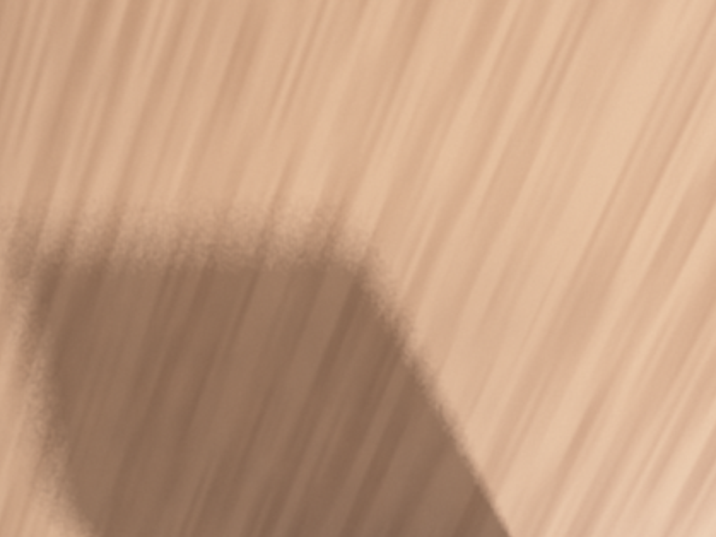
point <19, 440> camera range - 8 in.
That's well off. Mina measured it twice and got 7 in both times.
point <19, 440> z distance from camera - 7 in.
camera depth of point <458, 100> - 6 in.
